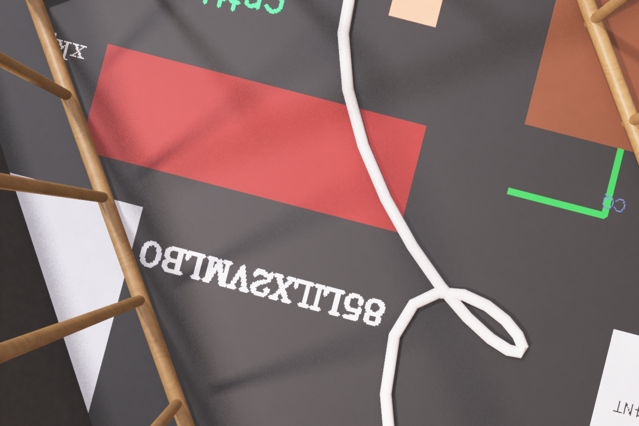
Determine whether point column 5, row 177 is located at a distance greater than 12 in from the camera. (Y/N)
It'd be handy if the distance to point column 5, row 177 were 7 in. N.
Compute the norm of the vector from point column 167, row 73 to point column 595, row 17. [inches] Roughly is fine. Somewhere around 8 in.
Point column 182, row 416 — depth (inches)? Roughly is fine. About 13 in.
